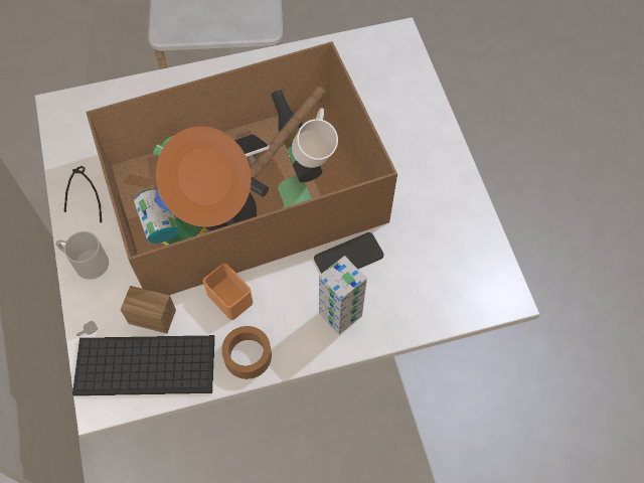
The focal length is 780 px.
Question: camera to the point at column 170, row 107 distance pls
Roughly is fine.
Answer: 1.9m.

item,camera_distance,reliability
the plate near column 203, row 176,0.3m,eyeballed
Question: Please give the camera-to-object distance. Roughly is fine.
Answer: 1.7m.

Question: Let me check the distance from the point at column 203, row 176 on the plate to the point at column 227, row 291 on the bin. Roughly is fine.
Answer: 0.3m.

